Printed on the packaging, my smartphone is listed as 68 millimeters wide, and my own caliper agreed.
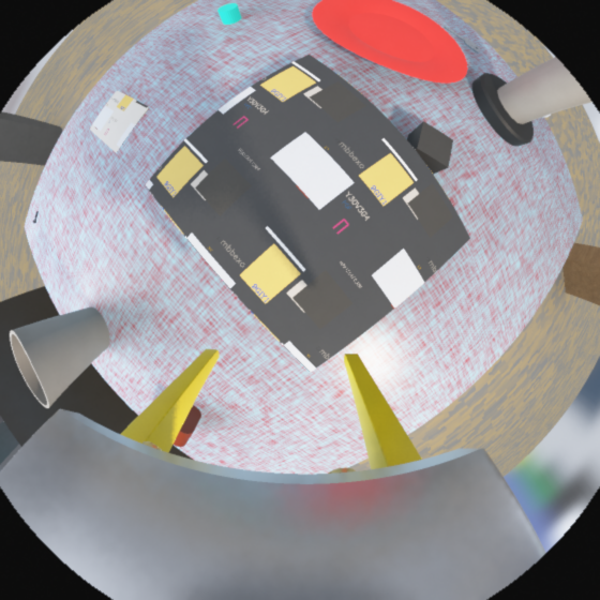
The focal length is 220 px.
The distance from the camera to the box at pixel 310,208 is 119 millimeters.
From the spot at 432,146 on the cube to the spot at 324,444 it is 287 millimeters.
